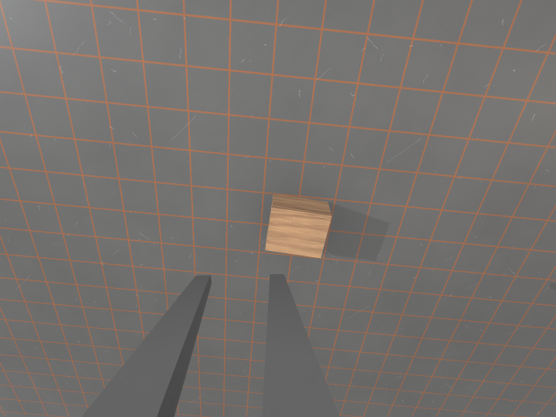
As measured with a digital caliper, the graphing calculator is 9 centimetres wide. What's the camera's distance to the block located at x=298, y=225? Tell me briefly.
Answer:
About 21 centimetres from the camera.
